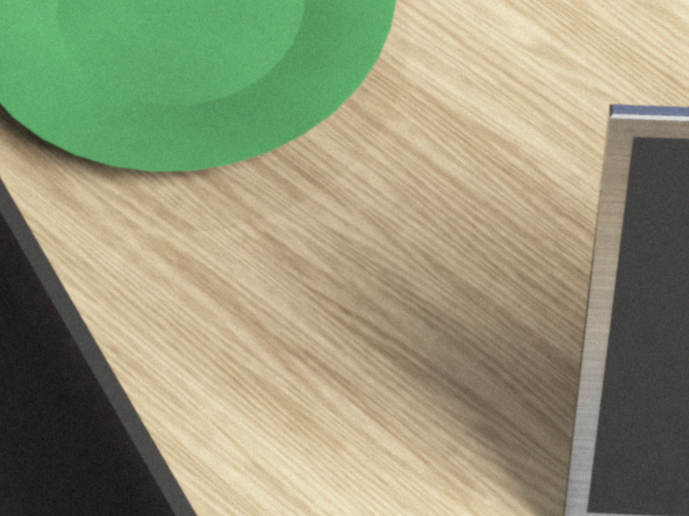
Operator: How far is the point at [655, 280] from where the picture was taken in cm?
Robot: Around 78.9 centimeters.
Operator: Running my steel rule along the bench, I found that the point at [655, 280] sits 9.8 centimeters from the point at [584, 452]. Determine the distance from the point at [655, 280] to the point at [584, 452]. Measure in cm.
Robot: It comes to 9.8 centimeters.
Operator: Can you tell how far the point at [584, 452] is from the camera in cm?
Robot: Depth: 85.4 centimeters.
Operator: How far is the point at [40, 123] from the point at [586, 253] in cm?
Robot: It comes to 26.3 centimeters.
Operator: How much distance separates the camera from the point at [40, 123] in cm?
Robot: 97.8 centimeters from the camera.
